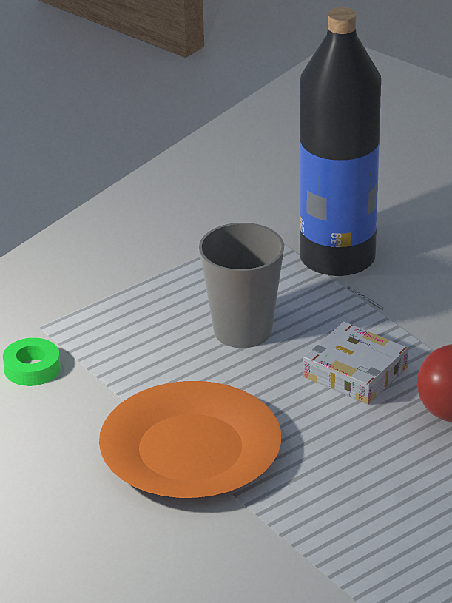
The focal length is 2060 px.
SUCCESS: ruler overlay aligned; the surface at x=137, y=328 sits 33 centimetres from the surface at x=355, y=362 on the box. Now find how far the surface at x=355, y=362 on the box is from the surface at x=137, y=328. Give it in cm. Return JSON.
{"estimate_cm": 33}
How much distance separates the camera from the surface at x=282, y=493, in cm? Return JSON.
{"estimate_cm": 262}
